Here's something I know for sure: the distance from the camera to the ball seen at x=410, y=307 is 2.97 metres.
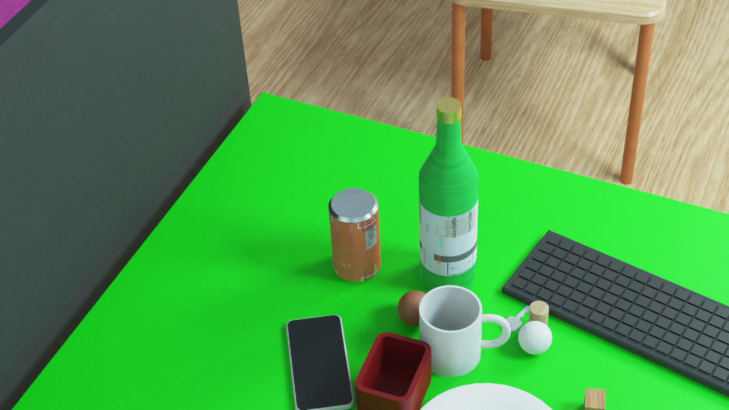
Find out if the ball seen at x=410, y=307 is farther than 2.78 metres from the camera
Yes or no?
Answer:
Yes
